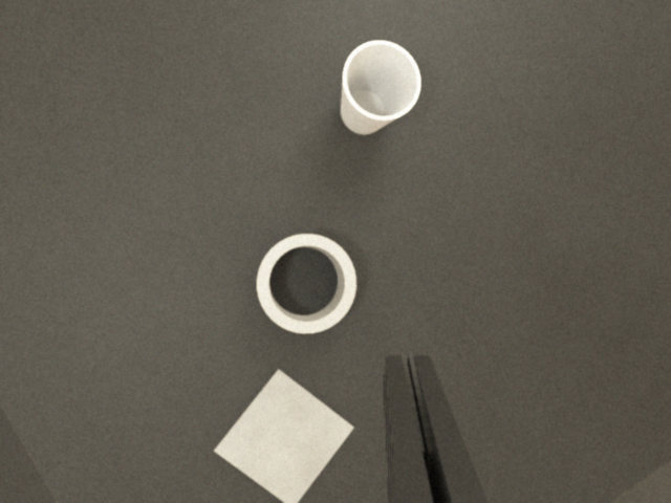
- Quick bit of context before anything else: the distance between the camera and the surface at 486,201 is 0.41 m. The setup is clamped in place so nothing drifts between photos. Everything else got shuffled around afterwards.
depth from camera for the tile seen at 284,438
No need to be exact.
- roughly 0.37 m
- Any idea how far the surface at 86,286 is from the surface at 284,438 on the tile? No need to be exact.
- roughly 0.22 m
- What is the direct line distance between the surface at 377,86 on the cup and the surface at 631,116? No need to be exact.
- roughly 0.28 m
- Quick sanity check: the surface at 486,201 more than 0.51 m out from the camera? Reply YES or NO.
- NO
